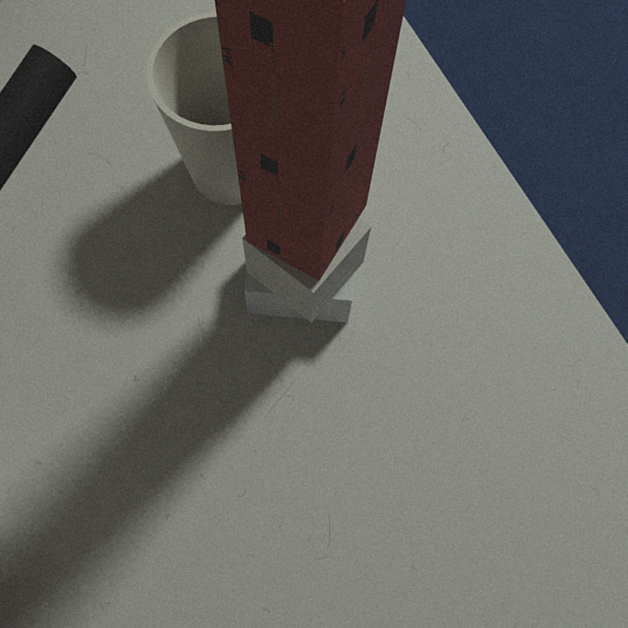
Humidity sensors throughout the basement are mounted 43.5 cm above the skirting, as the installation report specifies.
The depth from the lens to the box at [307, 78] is 22.8 cm.
